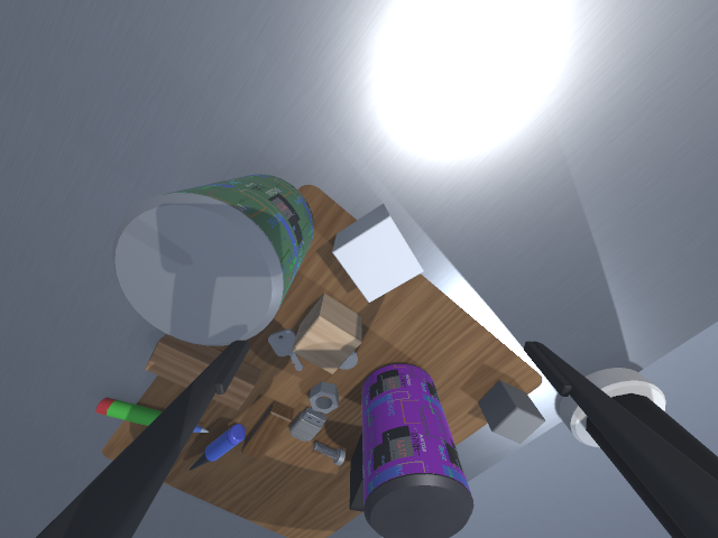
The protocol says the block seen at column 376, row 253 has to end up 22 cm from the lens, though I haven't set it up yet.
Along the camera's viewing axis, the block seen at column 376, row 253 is 18.7 cm out.
